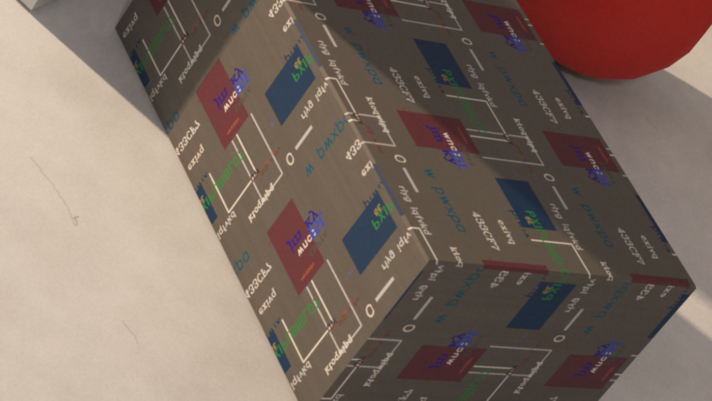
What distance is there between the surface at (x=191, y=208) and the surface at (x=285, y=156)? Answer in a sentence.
The distance from the surface at (x=191, y=208) to the surface at (x=285, y=156) is 41 millimetres.
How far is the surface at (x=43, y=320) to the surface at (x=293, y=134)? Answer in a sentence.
Between the surface at (x=43, y=320) and the surface at (x=293, y=134), the distance is 93 millimetres.
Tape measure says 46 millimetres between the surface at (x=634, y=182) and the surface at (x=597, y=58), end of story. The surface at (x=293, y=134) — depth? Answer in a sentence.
The range from the camera to the surface at (x=293, y=134) is 702 millimetres.
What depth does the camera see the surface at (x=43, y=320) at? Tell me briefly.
The surface at (x=43, y=320) sits 658 millimetres from the camera.
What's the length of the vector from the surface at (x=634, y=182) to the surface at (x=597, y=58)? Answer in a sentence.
The segment joining the surface at (x=634, y=182) and the surface at (x=597, y=58) has a length of 46 millimetres.
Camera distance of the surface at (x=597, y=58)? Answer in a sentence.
Seen from the camera, the surface at (x=597, y=58) lies at a depth of 888 millimetres.
